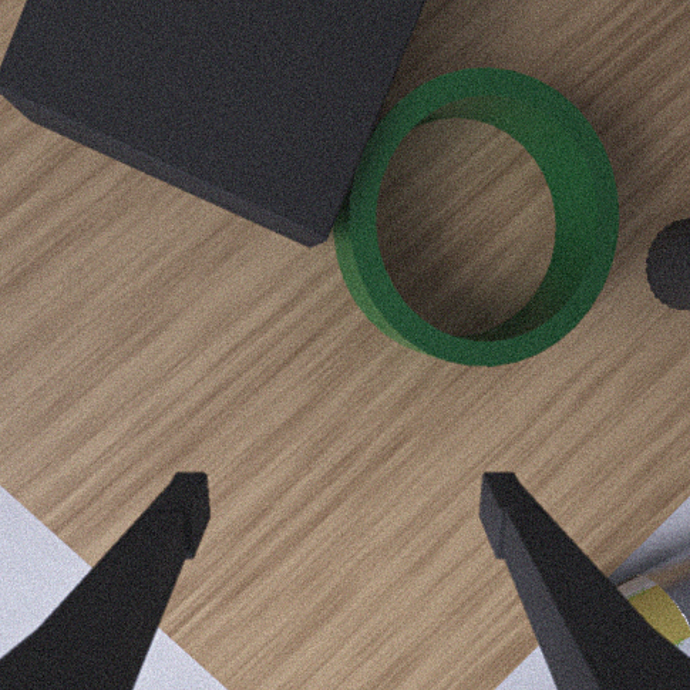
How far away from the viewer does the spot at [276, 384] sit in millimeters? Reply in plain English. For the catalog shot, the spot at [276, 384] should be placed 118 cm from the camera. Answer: 194 mm from the camera.
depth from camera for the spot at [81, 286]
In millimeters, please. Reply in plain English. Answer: The spot at [81, 286] sits about 178 mm away.
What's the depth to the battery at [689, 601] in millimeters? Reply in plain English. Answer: It's 207 mm away.
